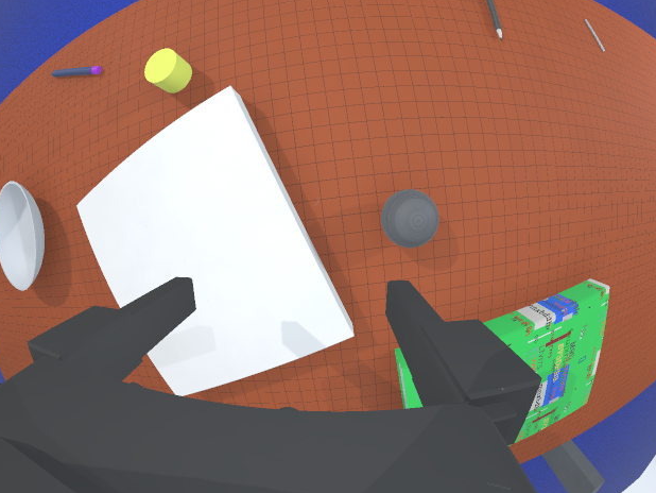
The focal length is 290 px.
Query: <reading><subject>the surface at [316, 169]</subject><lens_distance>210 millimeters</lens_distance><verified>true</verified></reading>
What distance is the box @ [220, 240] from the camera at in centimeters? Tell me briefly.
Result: 19.4 centimeters from the camera.
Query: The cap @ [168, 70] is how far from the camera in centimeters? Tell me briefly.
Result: 16.9 centimeters.
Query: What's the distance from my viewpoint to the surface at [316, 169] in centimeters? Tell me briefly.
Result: 21 centimeters, as you mentioned.
